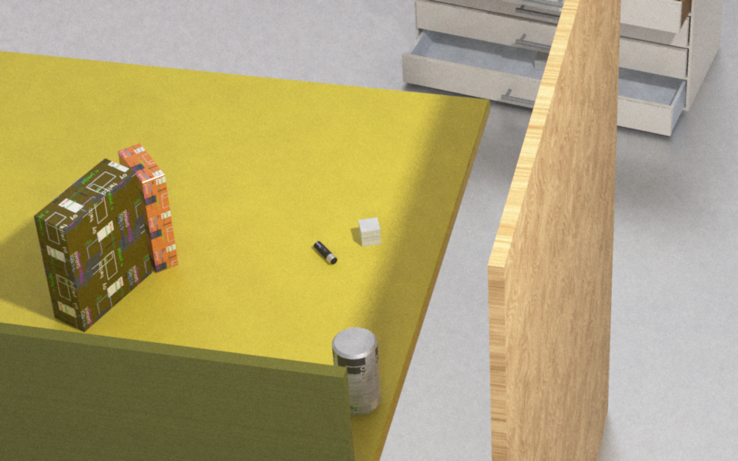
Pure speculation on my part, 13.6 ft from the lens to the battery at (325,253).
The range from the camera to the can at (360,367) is 9.7 ft.
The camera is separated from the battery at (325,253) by 10.8 ft.
